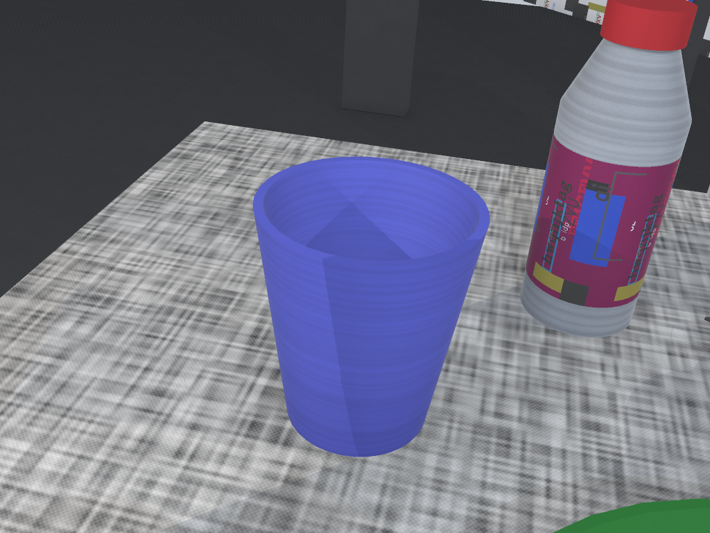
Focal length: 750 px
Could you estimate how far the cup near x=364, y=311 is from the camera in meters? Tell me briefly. About 0.205m from the camera.
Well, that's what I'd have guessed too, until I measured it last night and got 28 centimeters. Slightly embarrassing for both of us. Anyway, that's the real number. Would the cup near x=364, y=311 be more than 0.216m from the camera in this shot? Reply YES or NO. YES
